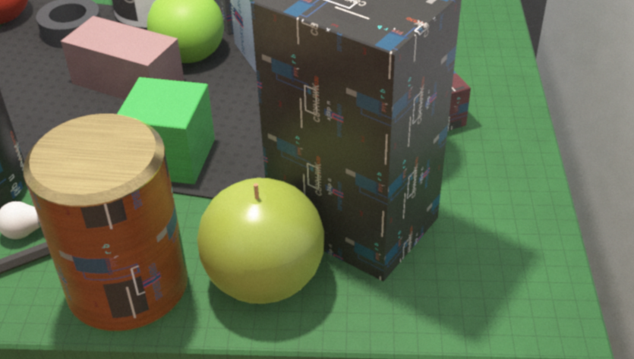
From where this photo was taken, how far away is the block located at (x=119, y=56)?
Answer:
about 631 mm
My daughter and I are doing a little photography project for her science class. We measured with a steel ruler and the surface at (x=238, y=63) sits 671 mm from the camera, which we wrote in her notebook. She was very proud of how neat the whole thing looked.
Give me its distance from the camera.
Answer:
671 mm
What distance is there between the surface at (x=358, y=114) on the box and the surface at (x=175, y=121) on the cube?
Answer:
about 155 mm
